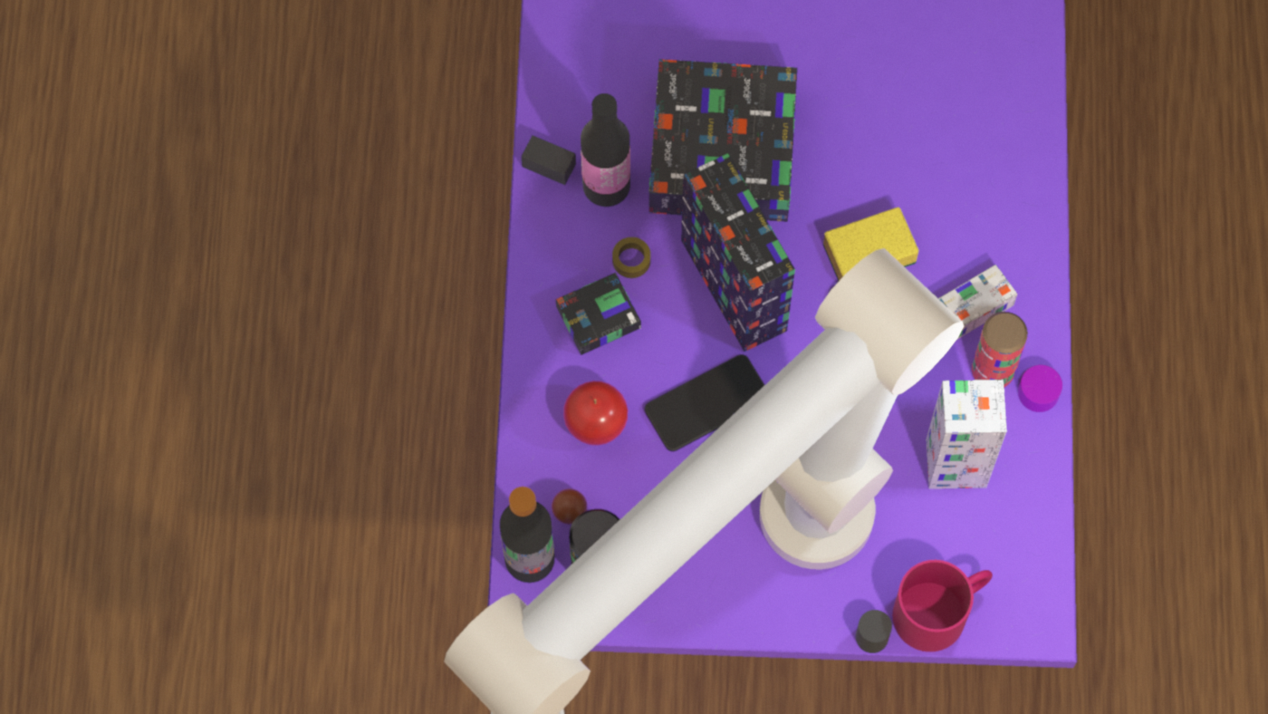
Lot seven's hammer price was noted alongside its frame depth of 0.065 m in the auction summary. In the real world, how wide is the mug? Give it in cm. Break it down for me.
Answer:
Depth ≈ 341.9 cm
Opposite edges: (901, 582), (967, 618)
Size in the image = √((967 − 901)² + (618 − 582)²) = 75 px
Focal length ≈ 2890 px
Physical size = depth × size in the image / focal length = 341.9 × 75 / 2890 = 8.9 cm
